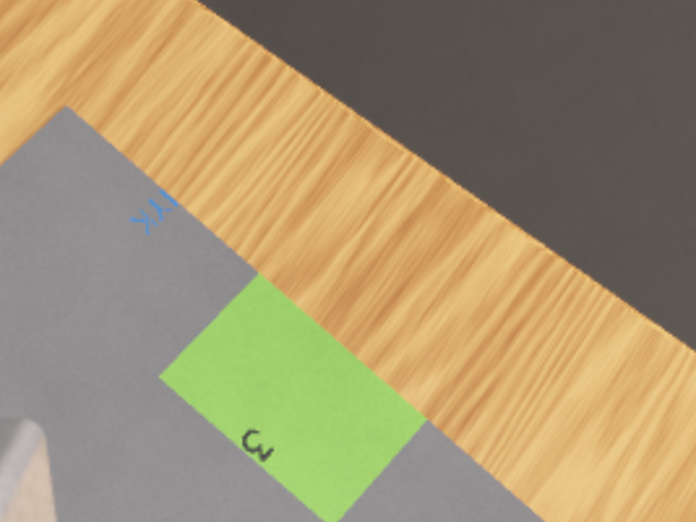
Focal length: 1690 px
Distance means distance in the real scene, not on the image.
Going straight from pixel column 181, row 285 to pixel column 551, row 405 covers 74 millimeters.
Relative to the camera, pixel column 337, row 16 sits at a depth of 1213 millimeters.
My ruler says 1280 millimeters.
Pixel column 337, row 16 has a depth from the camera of 1280 millimeters.
